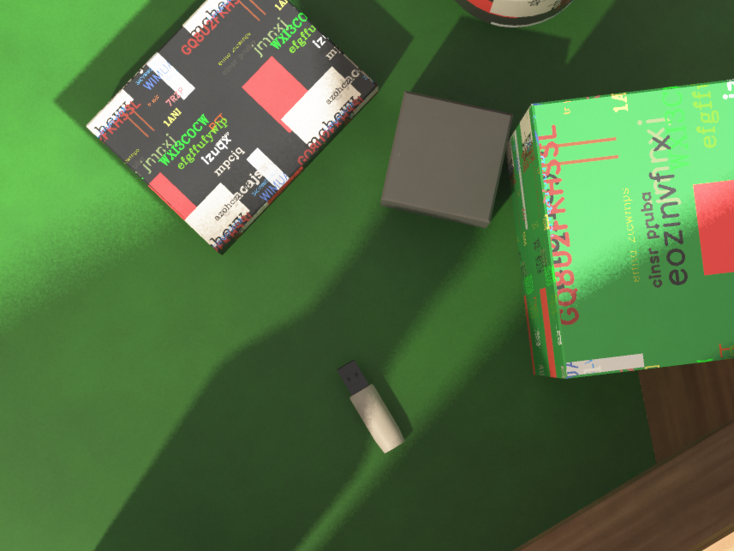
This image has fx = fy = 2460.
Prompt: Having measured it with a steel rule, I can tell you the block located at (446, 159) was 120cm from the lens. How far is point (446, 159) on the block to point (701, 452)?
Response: The distance from point (446, 159) on the block to point (701, 452) is 19.5cm.

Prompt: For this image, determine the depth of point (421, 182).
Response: Along the camera's viewing axis, point (421, 182) is 120cm out.

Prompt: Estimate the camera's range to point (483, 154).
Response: In camera coordinates, point (483, 154) has a depth of 120cm.

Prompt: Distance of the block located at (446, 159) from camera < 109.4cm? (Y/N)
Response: N.

